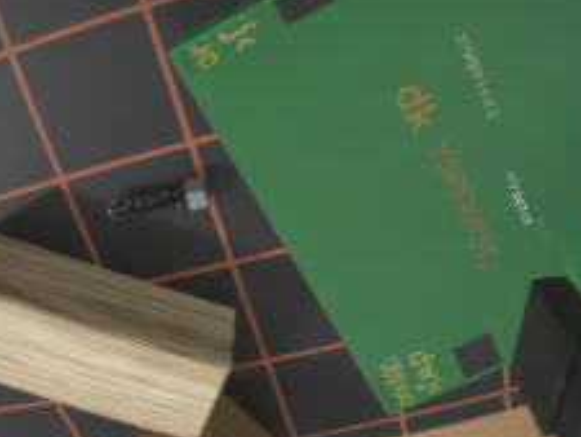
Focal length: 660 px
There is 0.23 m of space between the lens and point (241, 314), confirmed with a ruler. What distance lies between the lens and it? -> 0.23 m.
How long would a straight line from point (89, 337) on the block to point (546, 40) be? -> 0.158 m.
